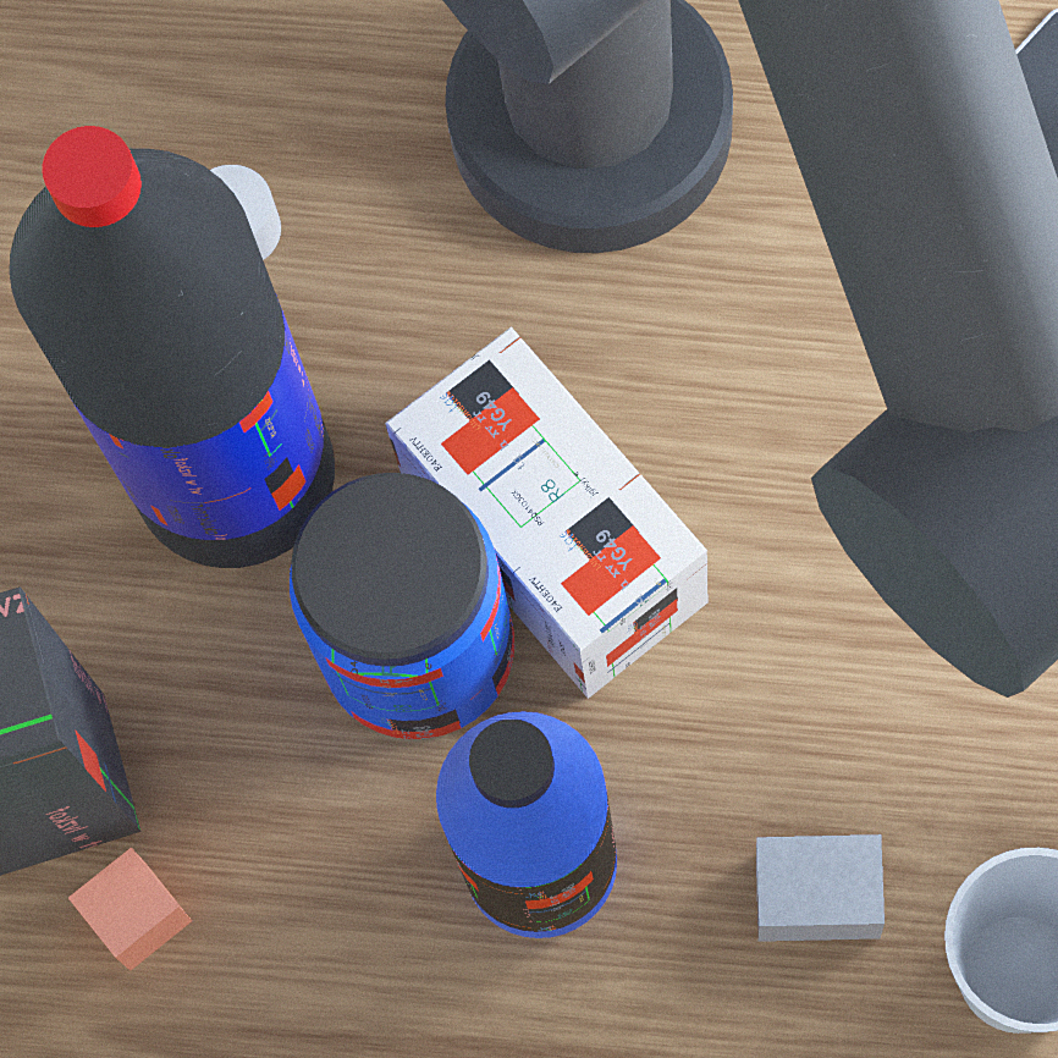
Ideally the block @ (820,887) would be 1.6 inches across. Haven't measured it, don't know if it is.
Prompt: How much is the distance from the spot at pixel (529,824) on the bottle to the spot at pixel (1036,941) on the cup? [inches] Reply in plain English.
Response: A straight line from the spot at pixel (529,824) on the bottle to the spot at pixel (1036,941) on the cup would be 9.9 inches long.

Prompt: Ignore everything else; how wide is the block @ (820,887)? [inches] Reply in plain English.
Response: In reality, the block @ (820,887) is 2 inches wide.

